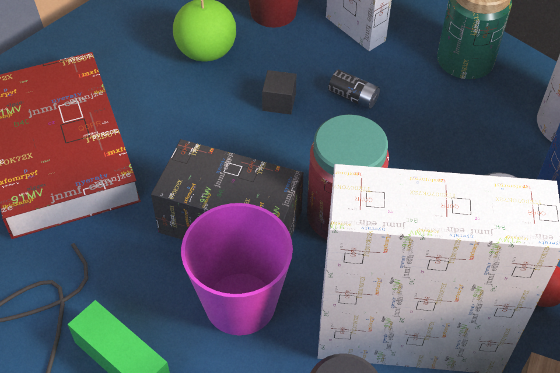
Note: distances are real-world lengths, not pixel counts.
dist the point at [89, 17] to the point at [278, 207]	39.4 cm.
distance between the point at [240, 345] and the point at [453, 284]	21.8 cm.
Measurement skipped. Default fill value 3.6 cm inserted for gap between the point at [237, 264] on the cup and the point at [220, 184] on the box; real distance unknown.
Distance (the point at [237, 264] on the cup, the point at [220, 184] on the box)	7.6 cm.
